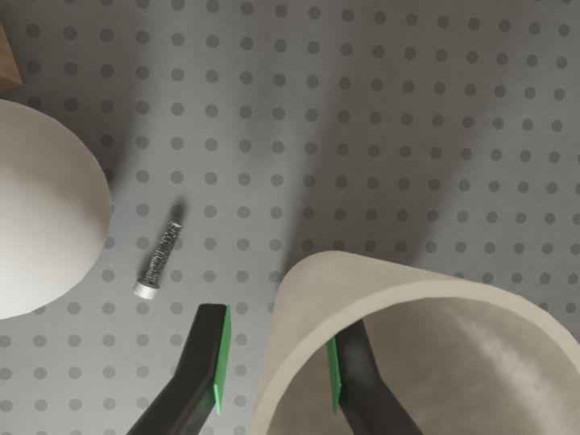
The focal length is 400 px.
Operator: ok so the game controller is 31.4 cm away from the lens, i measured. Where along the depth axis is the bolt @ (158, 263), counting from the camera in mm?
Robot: 154 millimetres
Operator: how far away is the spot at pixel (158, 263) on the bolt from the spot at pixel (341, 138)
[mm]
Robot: 88 millimetres
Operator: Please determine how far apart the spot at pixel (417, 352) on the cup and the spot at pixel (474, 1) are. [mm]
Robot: 142 millimetres
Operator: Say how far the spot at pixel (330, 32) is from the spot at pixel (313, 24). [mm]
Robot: 7 millimetres
